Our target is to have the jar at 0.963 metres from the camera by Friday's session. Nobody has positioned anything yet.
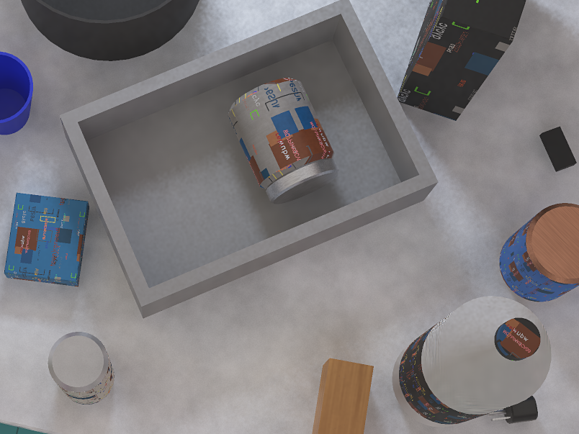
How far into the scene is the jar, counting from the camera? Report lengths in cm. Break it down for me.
Real span ≈ 7.7 cm
Edge pixels: (246, 157), (320, 123)
Span in pixels = sqrt((320 - 246)^2 + (157 - 123)^2) = 81 px
Focal length ≈ 1360 px
Depth = focal length * real span / span in pixels = 1360 * 7.7 / 81 = 129.3 cm
